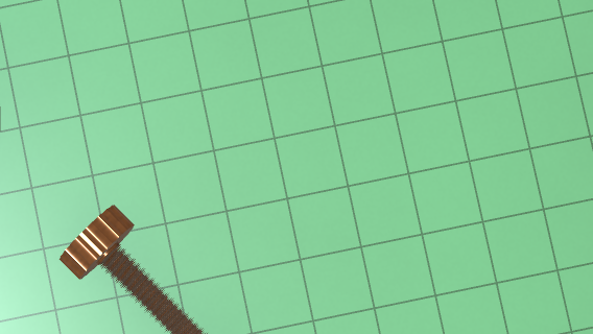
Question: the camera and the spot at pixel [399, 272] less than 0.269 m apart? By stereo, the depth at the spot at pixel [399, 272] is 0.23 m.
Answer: Yes

